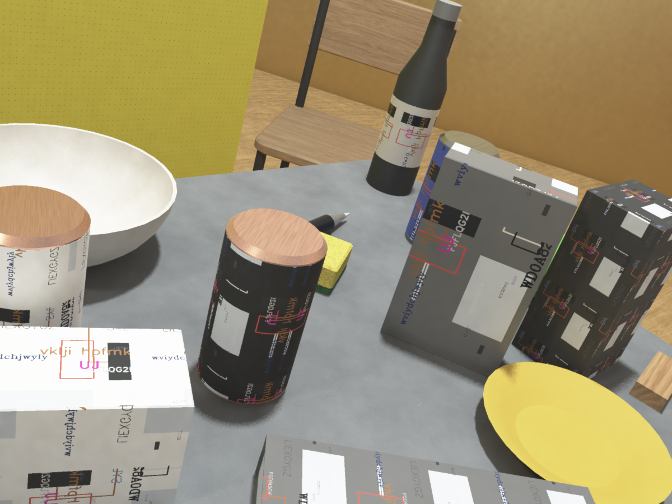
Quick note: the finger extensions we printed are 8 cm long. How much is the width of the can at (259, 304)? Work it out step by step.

Distance ≈ 43.7 cm
Endpoints: (212, 293), (305, 320)
Apparent span = √((305 - 212)² + (320 - 293)²) = 97 px
Focal length ≈ 670 px
Physical span = distance × apparent span / focal length = 43.7 × 97 / 670 = 6.3 cm
